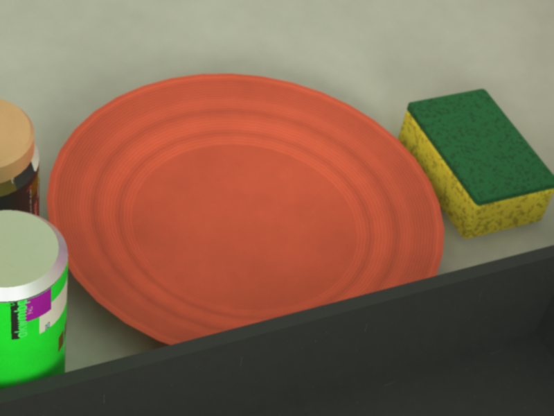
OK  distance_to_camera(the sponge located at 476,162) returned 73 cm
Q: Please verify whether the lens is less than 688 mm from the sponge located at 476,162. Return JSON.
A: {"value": false}
